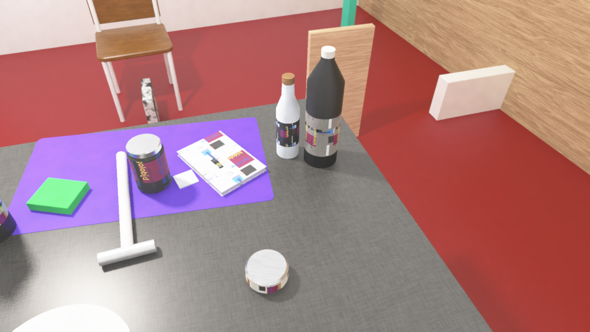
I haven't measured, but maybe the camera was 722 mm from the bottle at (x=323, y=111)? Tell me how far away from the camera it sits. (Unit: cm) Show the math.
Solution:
Actual size ≈ 8.4 cm
Edges: (306, 105), (341, 108)
Size in pixels = √((341 - 306)² + (108 - 105)²) = 35 px
Focal length ≈ 410 px
Depth = focal length × actual size / size in pixels = 410 × 8.4 / 35 = 98.4 cm
